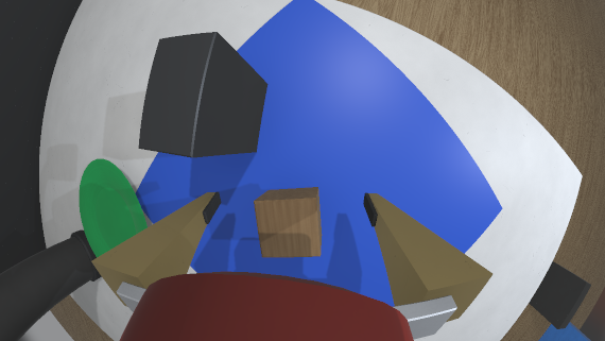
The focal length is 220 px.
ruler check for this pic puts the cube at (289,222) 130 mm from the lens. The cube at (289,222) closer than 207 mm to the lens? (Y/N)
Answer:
Y
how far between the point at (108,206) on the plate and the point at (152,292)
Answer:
It comes to 259 mm.
